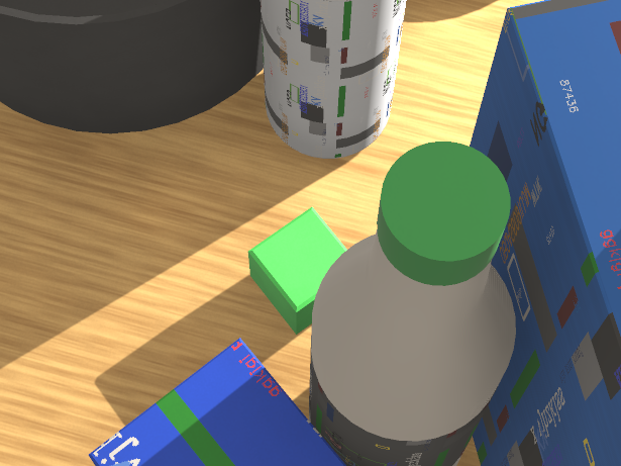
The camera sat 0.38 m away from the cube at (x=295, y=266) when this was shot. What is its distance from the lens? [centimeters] 38 centimetres
